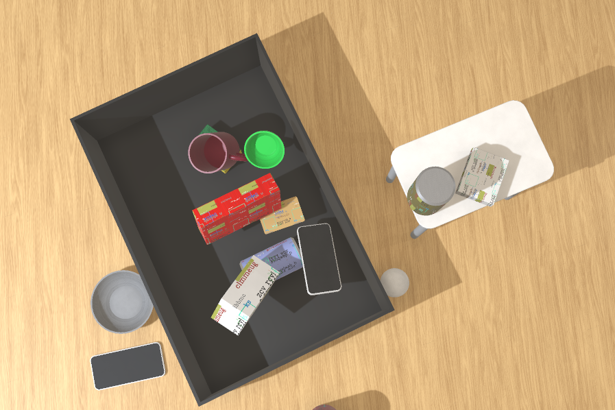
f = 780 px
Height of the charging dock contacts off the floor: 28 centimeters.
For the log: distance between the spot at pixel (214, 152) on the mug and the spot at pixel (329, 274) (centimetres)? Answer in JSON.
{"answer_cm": 35}
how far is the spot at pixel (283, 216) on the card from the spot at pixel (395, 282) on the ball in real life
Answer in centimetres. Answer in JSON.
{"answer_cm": 26}
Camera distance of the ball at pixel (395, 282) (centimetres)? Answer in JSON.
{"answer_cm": 156}
